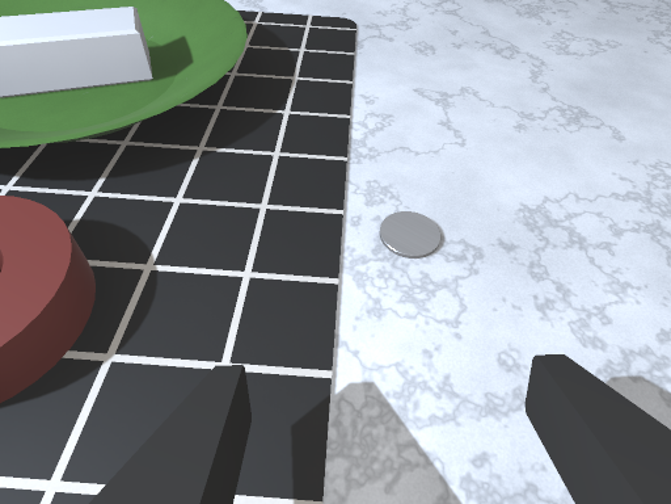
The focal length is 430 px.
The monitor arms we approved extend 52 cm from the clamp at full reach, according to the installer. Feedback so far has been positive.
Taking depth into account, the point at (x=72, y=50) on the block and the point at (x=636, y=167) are 26 cm apart.
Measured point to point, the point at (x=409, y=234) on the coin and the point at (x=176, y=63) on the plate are 16 cm apart.
